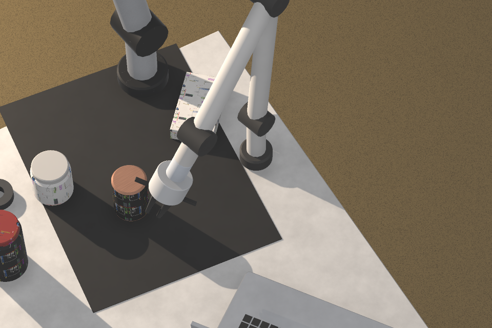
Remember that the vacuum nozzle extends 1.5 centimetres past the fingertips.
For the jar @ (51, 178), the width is 8 centimetres.
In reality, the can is 7 centimetres wide.
